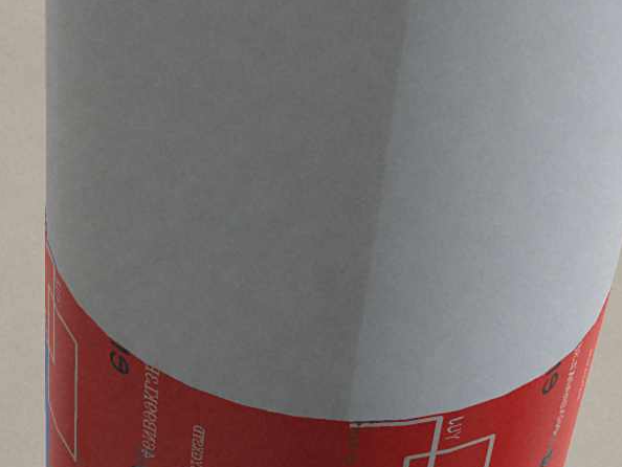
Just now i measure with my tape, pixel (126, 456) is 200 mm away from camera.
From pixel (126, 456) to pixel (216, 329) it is 27 mm.
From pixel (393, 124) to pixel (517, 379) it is 40 mm.
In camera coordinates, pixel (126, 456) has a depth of 200 mm.
